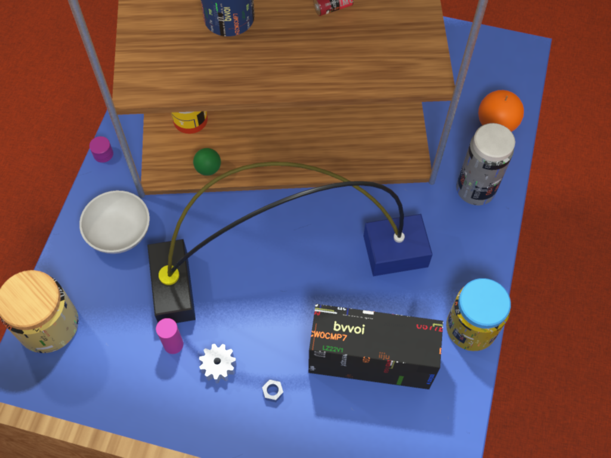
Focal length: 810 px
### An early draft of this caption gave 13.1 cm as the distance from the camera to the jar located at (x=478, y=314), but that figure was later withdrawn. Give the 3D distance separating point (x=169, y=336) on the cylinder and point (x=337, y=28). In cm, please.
approx 47.9 cm

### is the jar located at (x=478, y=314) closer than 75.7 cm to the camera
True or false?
false

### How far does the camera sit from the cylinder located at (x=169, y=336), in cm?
The camera is 109.3 cm from the cylinder located at (x=169, y=336).

